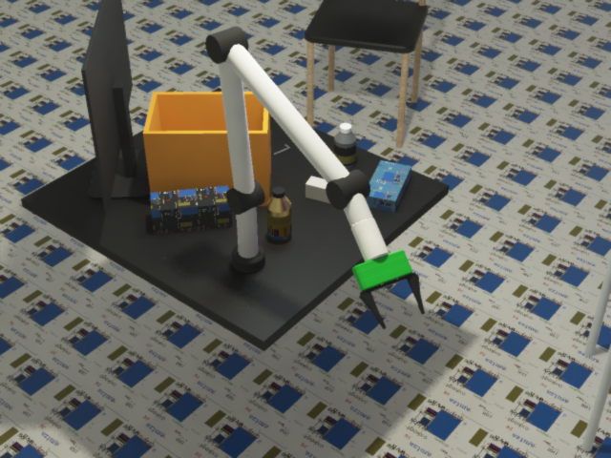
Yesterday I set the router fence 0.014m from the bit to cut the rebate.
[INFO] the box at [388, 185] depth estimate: 2.38m
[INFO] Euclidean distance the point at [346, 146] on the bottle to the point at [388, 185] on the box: 0.16m
